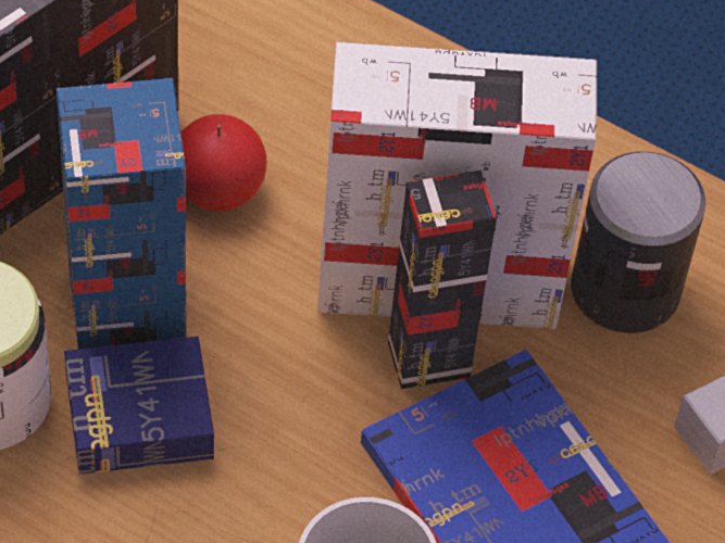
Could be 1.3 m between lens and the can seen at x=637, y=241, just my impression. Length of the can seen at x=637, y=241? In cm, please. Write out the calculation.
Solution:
Distance from the camera ≈ 174.2 cm
Edge pixels: (618, 332), (657, 154)
Apparent size = √((657 − 618)² + (332 − 154)²) = 182 px
Focal length ≈ 2680 px
True size = distance from the camera × apparent size ÷ focal length = 174.2 × 182 ÷ 2680 = 11.8 cm
